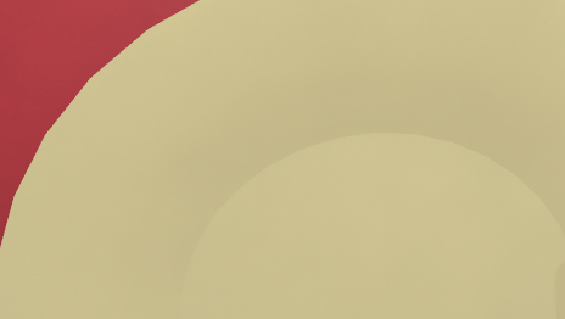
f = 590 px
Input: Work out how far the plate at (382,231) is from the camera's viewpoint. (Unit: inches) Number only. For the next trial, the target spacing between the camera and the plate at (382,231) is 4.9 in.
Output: 6.6
